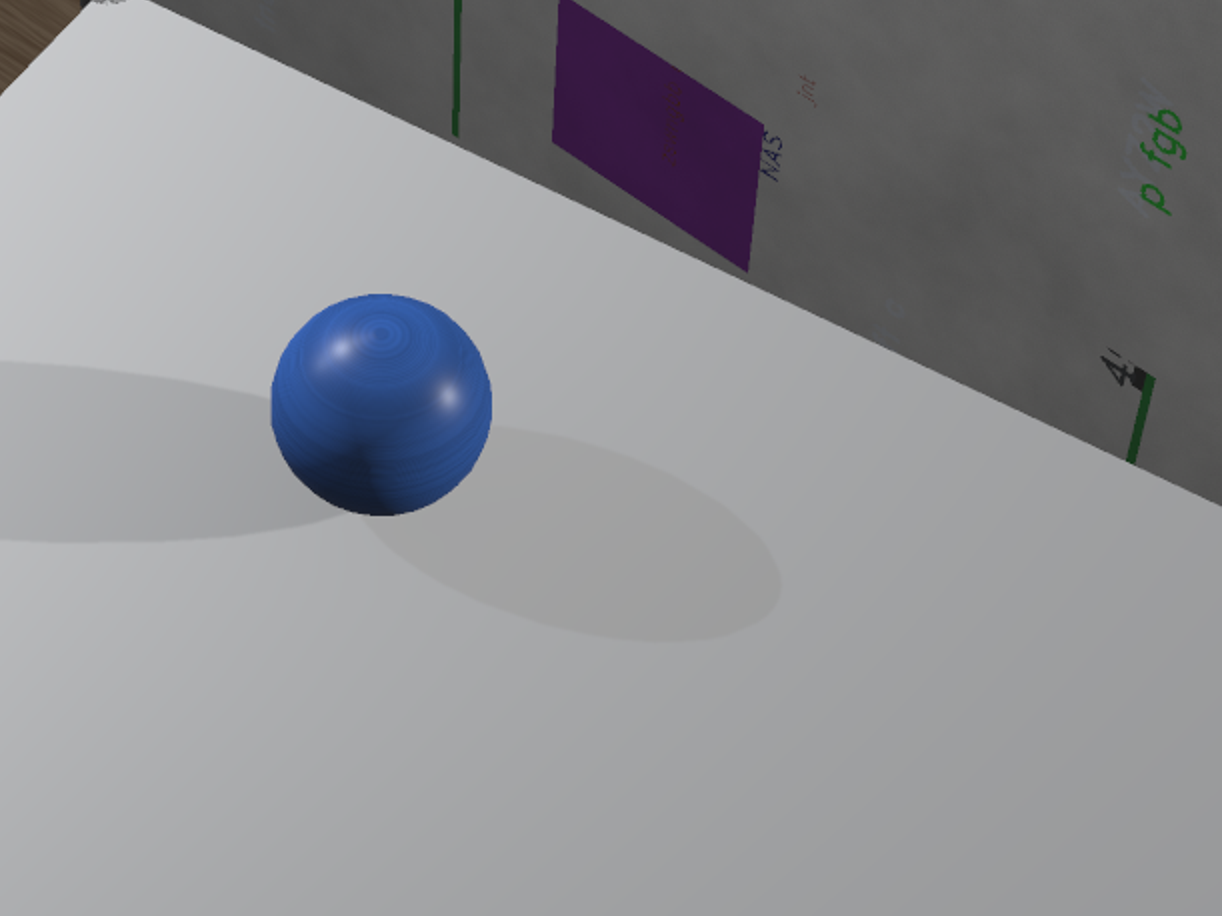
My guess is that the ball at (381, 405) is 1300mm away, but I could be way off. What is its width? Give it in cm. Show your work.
Depth ≈ 68.9 cm
Edges: (271, 405), (491, 405)
Size in pixels = 491 − 271 = 220 px
Focal length ≈ 3900 px
Physical size = depth × size in pixels / focal length = 68.9 × 220 / 3900 = 3.9 cm
